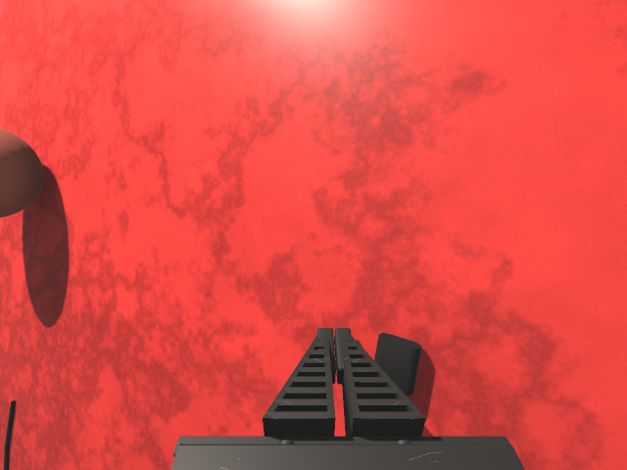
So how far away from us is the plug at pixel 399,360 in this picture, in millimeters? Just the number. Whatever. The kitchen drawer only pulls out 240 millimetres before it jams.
133
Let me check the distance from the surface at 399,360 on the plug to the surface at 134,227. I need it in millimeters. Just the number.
189
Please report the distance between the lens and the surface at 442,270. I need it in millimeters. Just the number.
133
